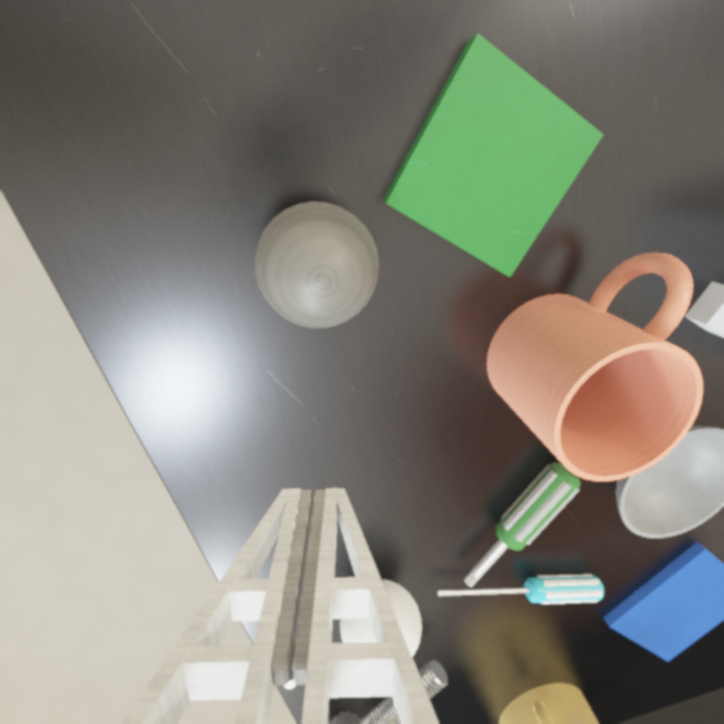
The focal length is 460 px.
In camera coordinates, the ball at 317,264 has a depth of 18.6 centimeters.
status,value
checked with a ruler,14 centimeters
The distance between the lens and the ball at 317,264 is 14 centimeters.
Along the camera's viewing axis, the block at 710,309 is 21.1 centimeters out.
